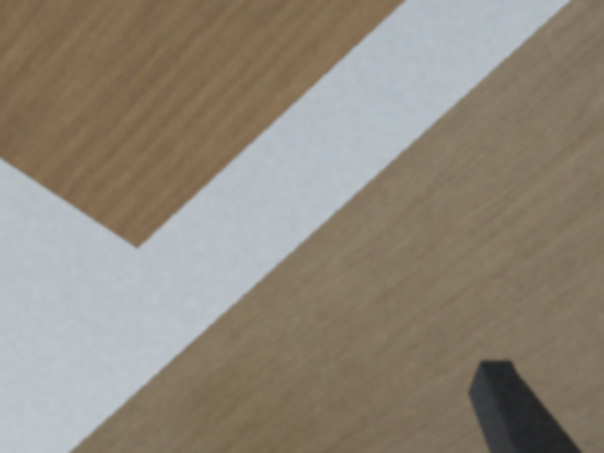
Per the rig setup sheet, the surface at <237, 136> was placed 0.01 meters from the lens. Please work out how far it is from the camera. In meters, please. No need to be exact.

It looks closer to 0.34 meters, so I'd double-check that 0.01 meters.

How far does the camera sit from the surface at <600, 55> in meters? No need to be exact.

Looks like 1.37 meters.

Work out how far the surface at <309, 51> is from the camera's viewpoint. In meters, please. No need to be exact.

Roughly 0.32 meters from the viewpoint.

